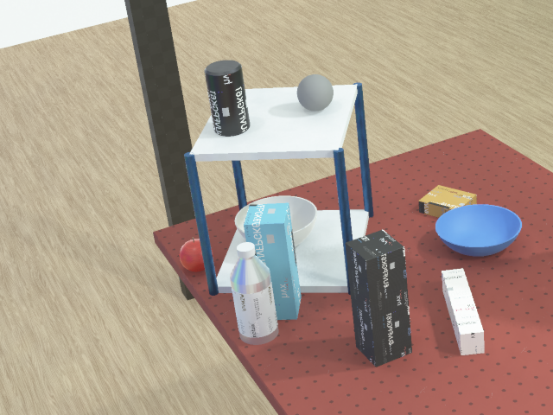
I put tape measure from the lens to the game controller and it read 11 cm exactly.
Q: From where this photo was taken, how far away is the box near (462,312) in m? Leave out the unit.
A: 1.75
